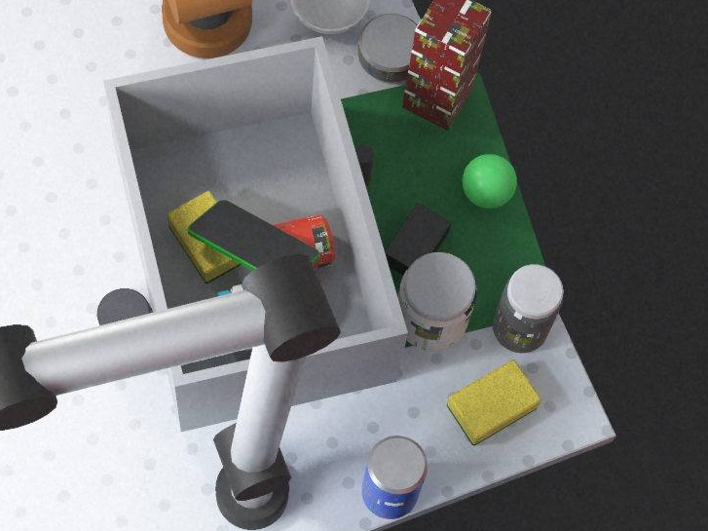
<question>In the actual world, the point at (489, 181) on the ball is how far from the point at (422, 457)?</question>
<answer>It comes to 1.2 feet.</answer>
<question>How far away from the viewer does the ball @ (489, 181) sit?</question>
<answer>6.8 feet, roughly.</answer>
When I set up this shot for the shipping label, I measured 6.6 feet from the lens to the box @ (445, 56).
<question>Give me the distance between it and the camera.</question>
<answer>6.6 feet from the camera.</answer>
